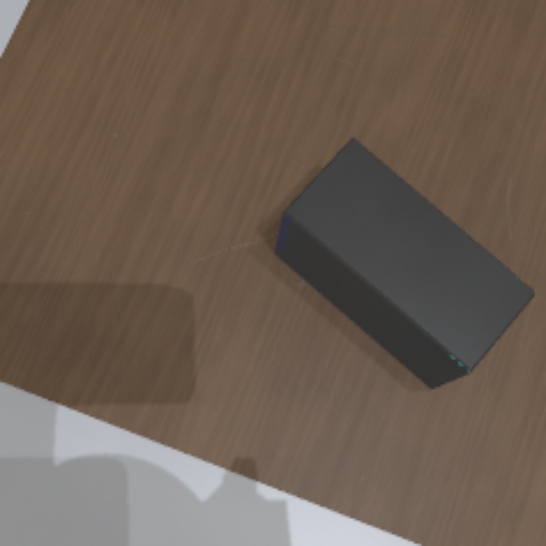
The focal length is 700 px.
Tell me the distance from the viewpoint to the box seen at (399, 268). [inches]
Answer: 8.1
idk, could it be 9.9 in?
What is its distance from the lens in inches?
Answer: 8.1
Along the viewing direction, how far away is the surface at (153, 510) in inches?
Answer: 8.8
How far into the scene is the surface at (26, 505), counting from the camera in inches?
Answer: 8.7
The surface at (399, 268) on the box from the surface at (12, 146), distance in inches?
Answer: 5.7
